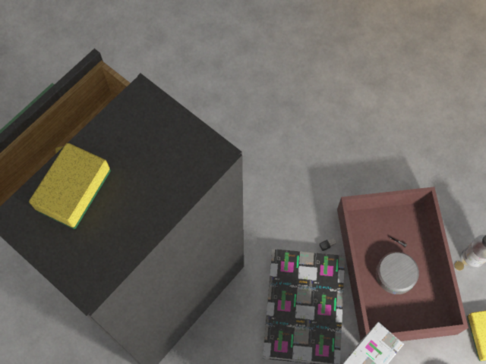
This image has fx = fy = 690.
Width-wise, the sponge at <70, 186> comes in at 2.6 inches.
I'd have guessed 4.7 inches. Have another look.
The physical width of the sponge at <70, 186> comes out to 2.6 inches.
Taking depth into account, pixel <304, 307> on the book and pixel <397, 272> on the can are 8.1 inches apart.
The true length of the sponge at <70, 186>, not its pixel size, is 3.8 inches.
